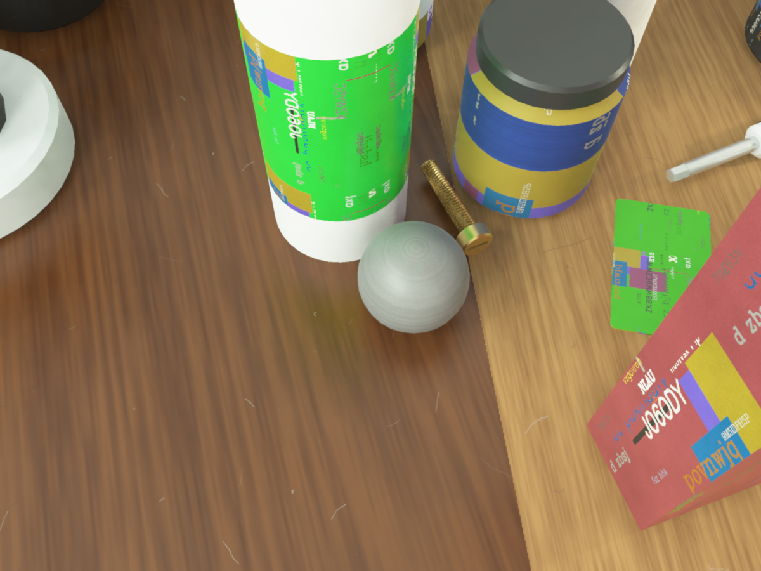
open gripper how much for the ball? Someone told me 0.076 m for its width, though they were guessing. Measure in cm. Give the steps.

Depth ≈ 37.4 cm
Edges: (357, 276), (469, 276)
Size in pixels = 469 − 357 = 112 px
Focal length ≈ 760 px
True size = depth × size in pixels / focal length = 37.4 × 112 / 760 = 5.5 cm
